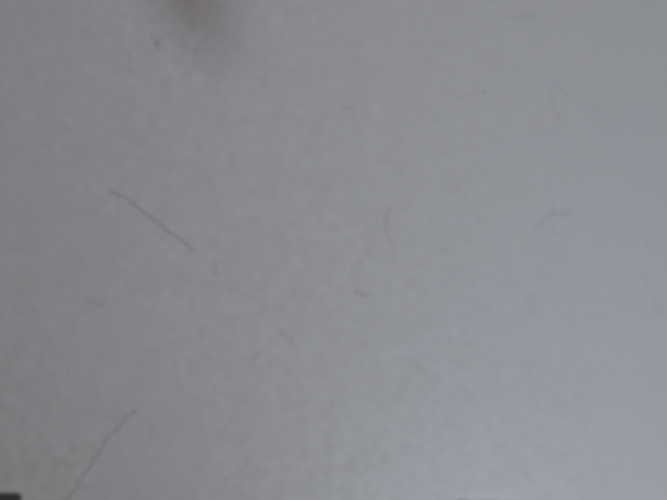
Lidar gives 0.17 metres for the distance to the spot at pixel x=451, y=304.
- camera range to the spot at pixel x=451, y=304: 0.17 metres
